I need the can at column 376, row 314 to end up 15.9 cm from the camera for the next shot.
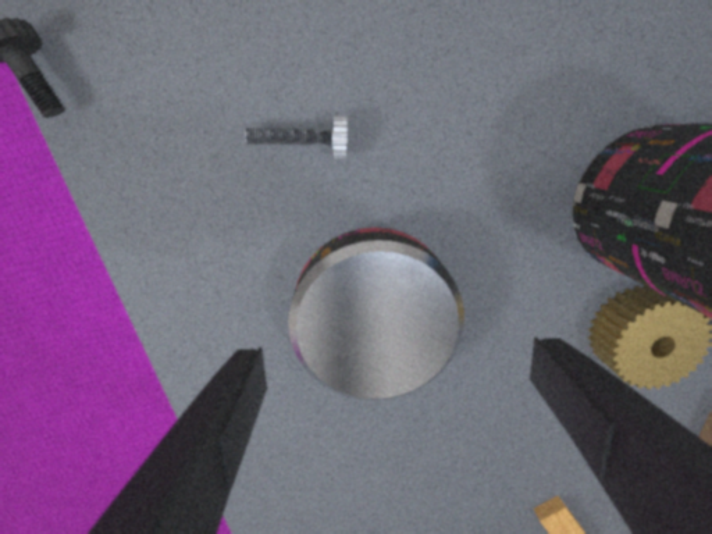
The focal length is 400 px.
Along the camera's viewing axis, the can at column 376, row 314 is 18.7 cm out.
